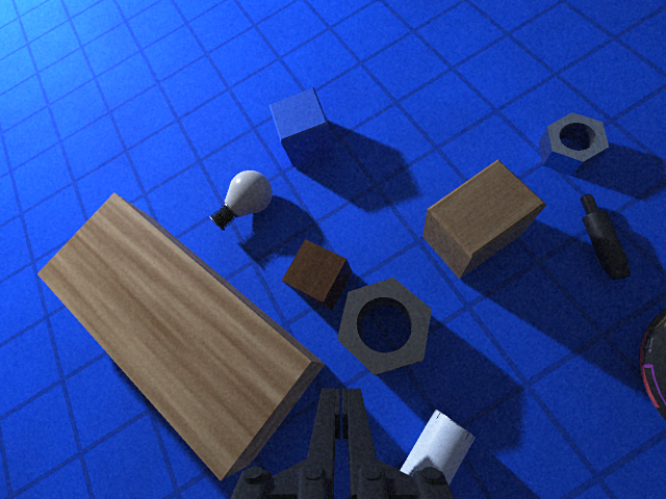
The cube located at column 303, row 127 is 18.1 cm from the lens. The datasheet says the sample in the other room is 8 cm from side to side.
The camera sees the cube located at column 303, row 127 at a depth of 18.1 cm.
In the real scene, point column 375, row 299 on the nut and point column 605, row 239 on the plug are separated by 10 cm, point to point.
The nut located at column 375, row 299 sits 15.6 cm from the camera.
